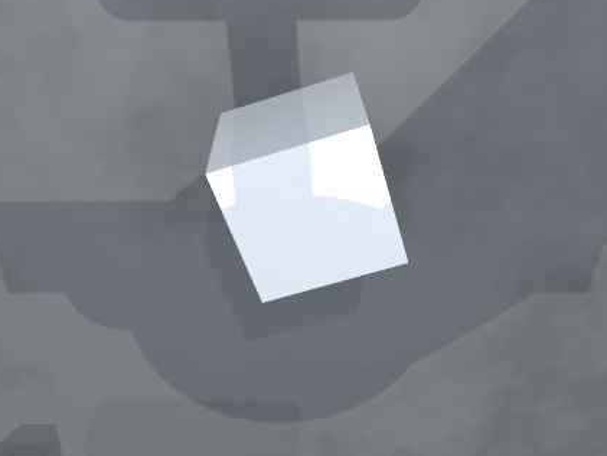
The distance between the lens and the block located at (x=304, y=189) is 13 cm.
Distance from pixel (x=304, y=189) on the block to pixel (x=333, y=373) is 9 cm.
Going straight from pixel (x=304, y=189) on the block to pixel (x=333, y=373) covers 9 cm.
